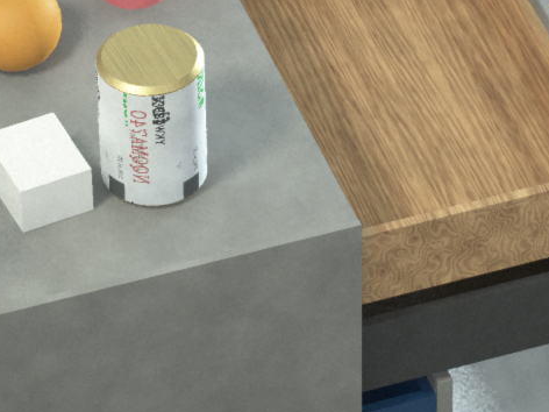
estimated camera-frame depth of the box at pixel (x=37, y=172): 3.18 m
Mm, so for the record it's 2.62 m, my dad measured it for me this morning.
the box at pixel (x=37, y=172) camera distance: 2.62 m
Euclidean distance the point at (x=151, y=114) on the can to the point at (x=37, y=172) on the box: 0.08 m
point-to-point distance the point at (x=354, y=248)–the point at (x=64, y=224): 0.17 m
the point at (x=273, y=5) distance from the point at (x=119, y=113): 0.31 m
